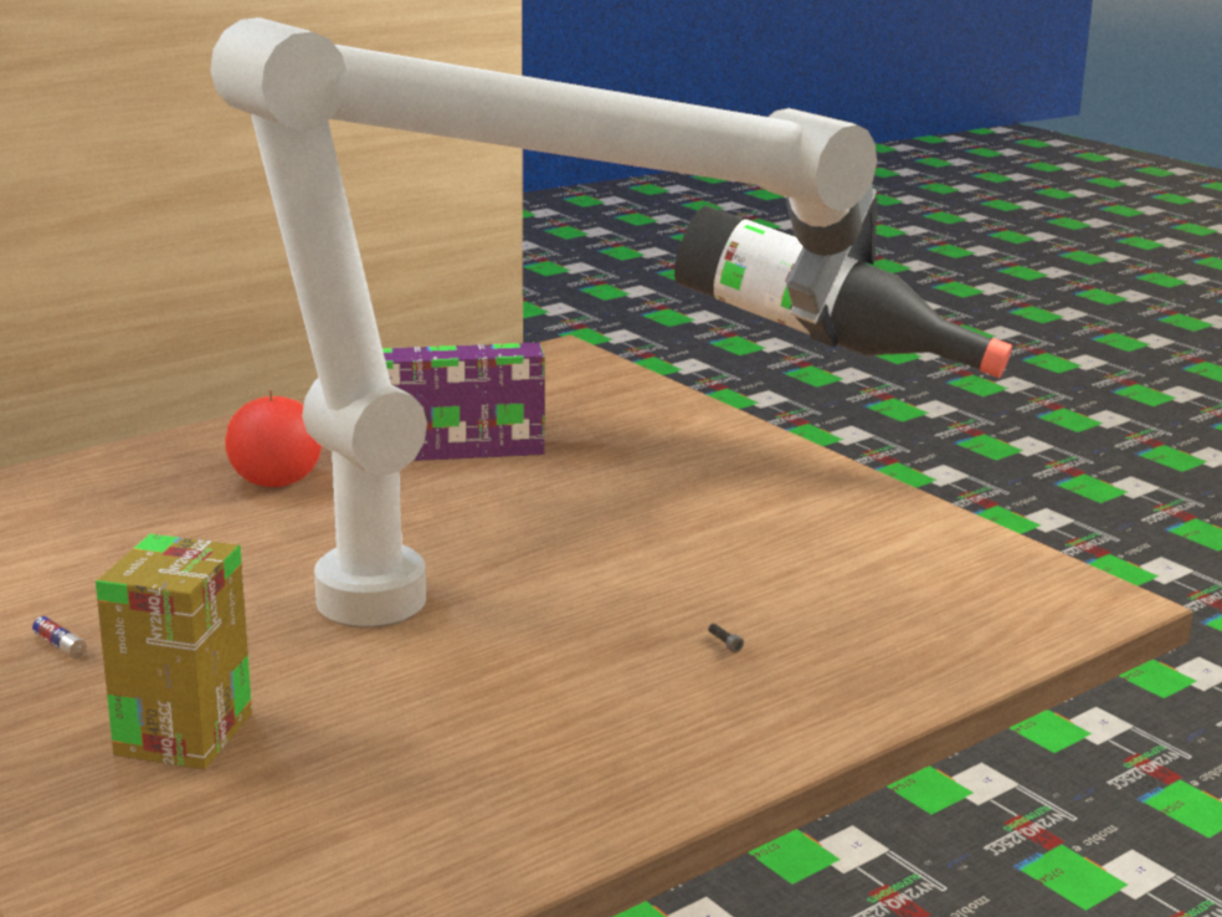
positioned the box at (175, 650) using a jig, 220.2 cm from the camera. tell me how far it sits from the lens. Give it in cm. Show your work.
Depth = 220.2 cm (your figure)
No estimate is needed, so the answer is 220.2 cm.
